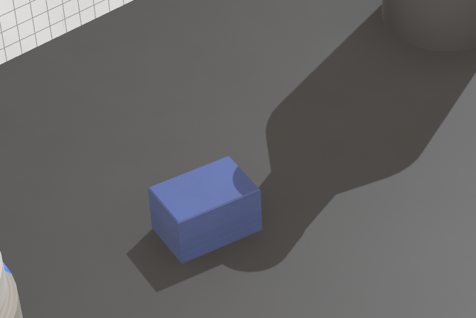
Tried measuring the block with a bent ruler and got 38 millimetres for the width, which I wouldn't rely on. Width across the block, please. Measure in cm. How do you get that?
Distance ≈ 75.2 cm
Edge pixels: (190, 171), (221, 246)
Span in pixels = √((221 − 190)² + (246 − 171)²) = 81 px
Focal length ≈ 1500 px
Real span = distance × span in pixels ÷ focal length = 75.2 × 81 ÷ 1500 = 4.1 cm
